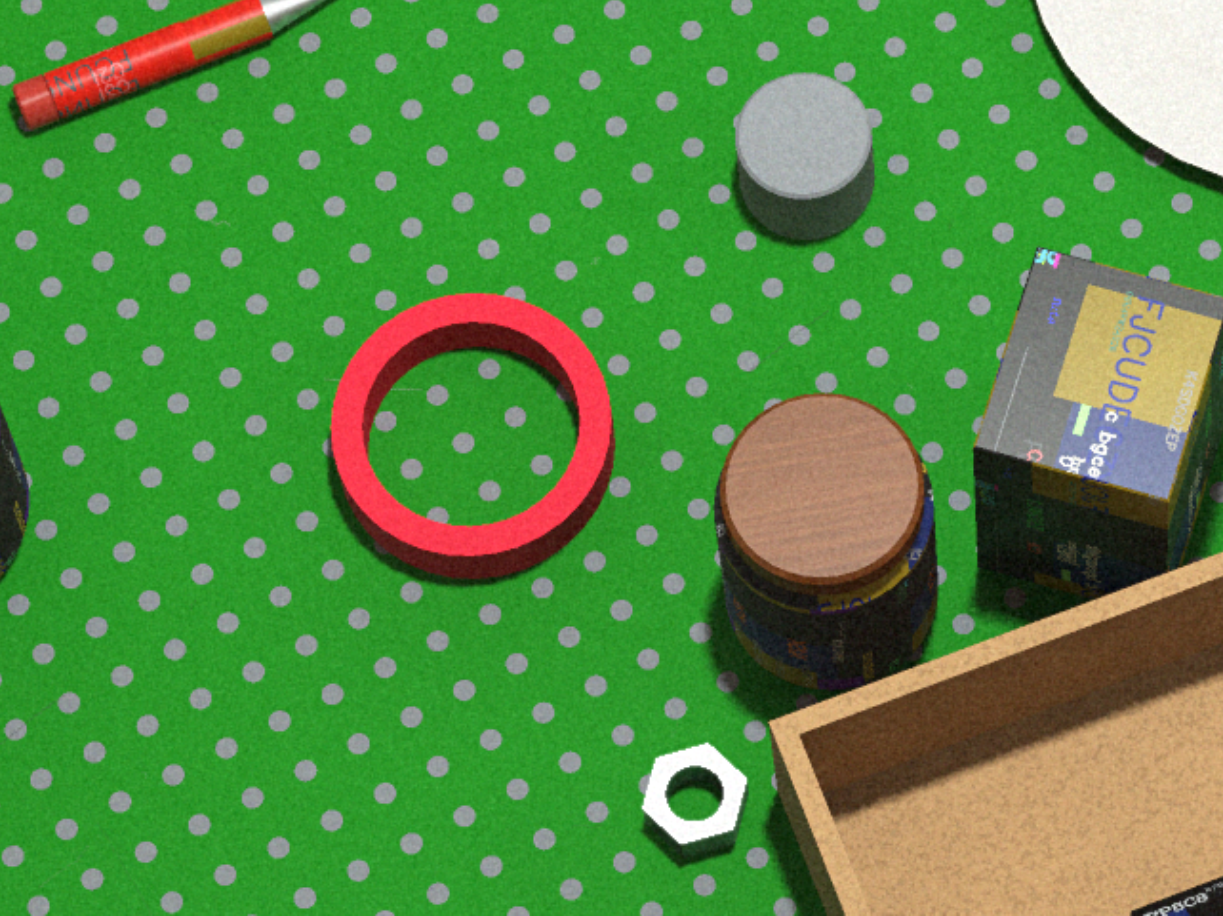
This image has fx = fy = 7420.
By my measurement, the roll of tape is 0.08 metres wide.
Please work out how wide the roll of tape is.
0.08 metres
